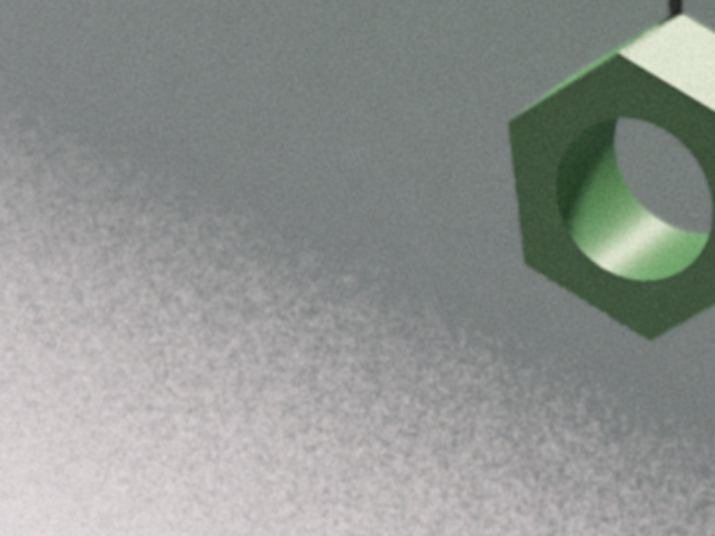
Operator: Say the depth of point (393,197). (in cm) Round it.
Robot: 126
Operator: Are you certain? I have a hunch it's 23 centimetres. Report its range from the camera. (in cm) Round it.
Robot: 126
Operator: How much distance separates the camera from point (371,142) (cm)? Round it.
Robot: 130
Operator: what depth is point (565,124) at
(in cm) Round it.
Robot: 73
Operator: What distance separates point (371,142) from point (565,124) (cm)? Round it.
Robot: 57
